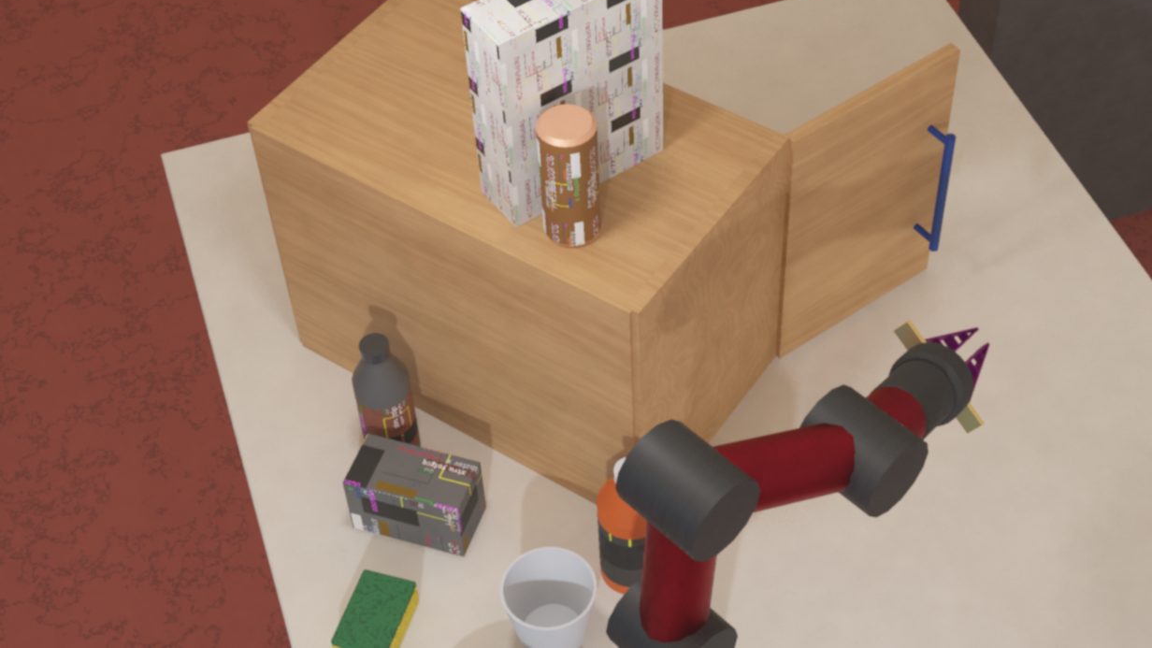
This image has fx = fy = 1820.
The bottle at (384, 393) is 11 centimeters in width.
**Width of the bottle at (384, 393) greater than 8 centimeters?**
yes

